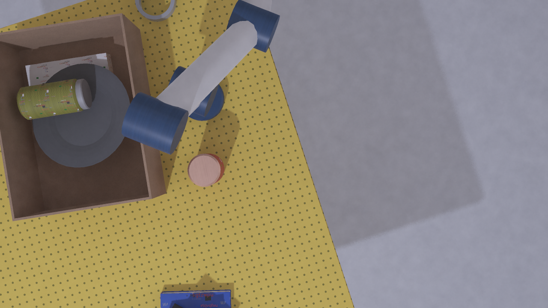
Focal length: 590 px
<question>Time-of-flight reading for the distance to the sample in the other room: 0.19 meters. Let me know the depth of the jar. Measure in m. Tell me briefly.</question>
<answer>Roughly 1.3 meters.</answer>
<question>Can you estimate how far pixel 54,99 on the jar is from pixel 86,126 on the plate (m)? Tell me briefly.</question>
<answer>It comes to 0.1 meters.</answer>
